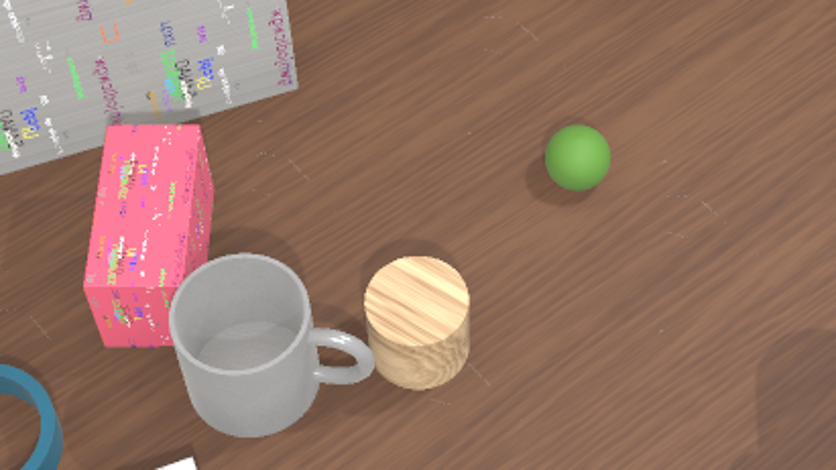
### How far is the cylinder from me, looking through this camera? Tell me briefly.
Approximately 0.989 metres.

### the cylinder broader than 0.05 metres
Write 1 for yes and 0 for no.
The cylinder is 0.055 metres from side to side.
1

